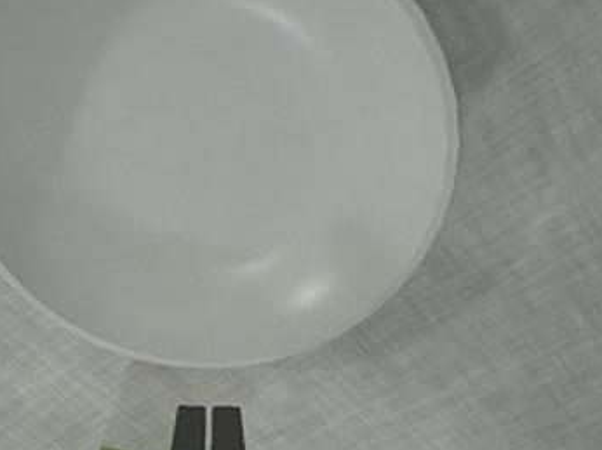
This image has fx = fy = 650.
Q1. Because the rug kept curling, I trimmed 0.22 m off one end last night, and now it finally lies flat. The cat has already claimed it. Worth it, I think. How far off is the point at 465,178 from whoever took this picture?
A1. 0.217 m.

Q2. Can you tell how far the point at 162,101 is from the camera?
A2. 0.193 m.

